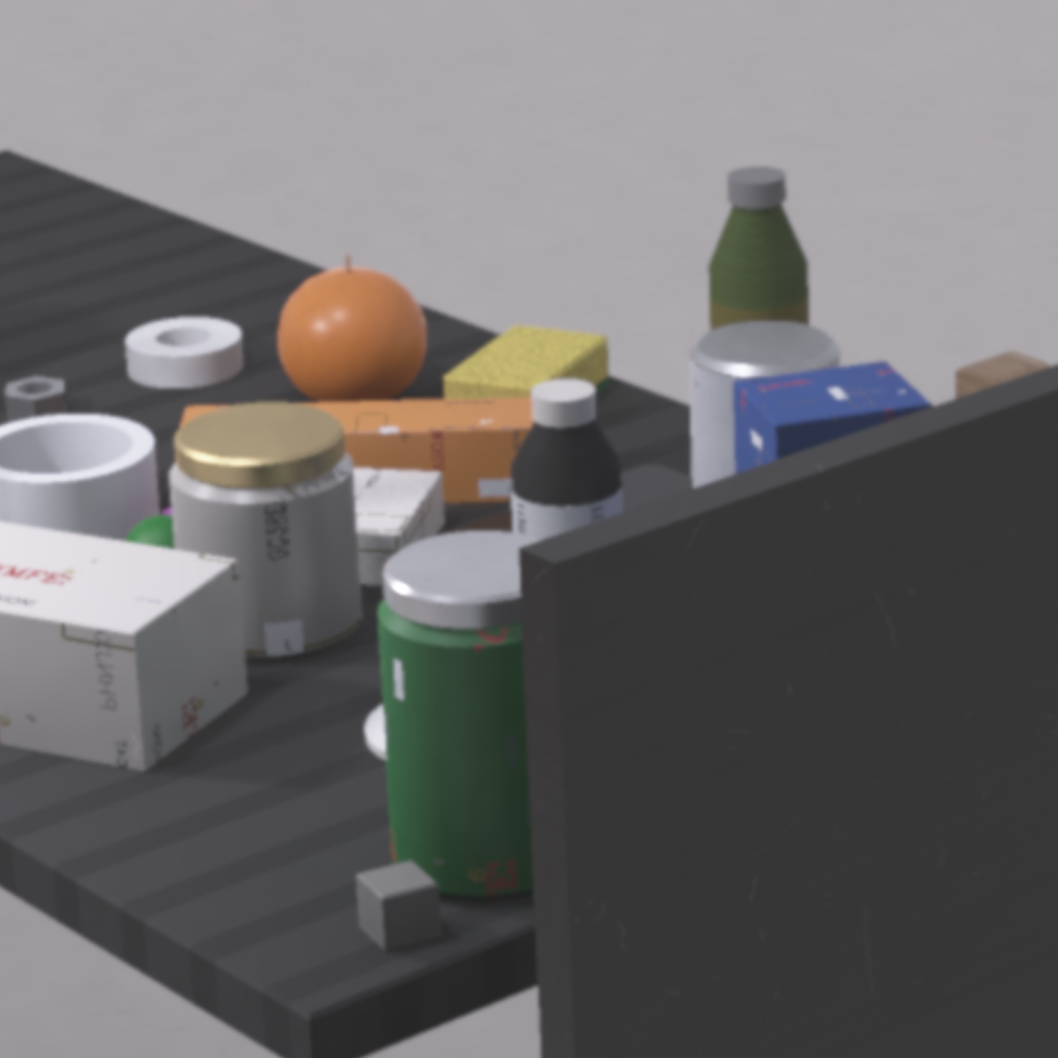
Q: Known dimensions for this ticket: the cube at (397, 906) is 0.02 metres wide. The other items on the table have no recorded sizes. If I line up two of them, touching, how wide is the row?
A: Going by the figure you gave, it's 0.04 metres.
